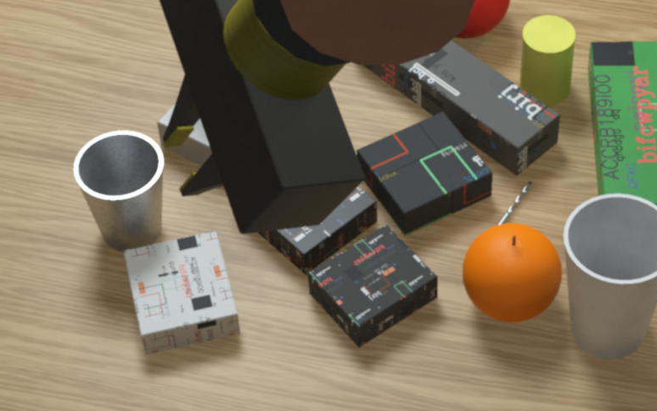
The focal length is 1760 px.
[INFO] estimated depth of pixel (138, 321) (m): 1.32
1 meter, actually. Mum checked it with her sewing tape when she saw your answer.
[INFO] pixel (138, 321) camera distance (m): 1
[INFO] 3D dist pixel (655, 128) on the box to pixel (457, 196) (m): 0.13
